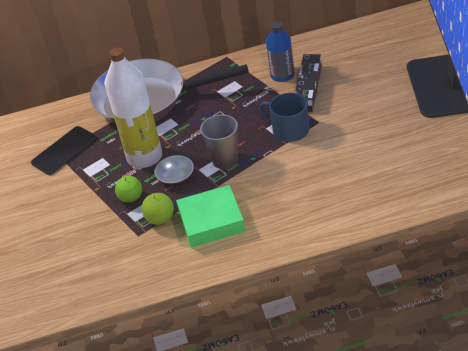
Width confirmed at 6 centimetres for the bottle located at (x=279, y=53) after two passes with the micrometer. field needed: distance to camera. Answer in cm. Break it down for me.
Physical size: about 6.0 cm (as stated)
Edge pixels: (267, 53), (291, 50)
Size in the image = sqrt((291 - 267)^2 + (53 - 50)^2) = 24 px
Focal length: about 950 px
Depth = focal length * physical size / size in the image = 950 * 6.0 / 24 = 237.5 cm
